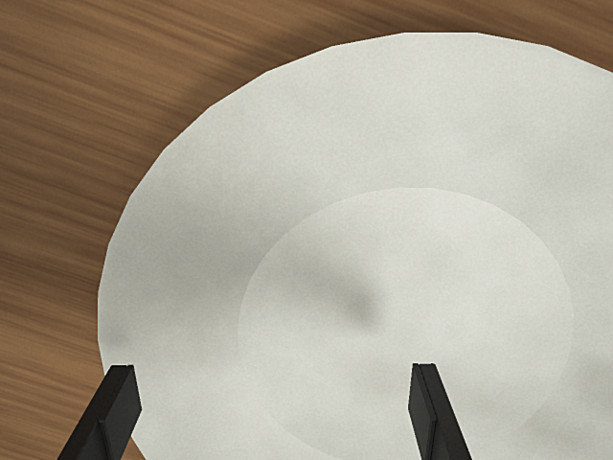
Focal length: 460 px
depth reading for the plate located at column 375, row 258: 15.8 centimetres.
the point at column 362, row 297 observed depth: 16.4 centimetres.
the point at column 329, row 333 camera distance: 17 centimetres.
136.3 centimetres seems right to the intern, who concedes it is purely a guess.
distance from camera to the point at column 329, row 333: 17 centimetres.
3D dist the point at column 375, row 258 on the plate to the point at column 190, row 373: 8.1 centimetres.
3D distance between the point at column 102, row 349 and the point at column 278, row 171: 8.7 centimetres.
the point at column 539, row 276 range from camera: 15.7 centimetres.
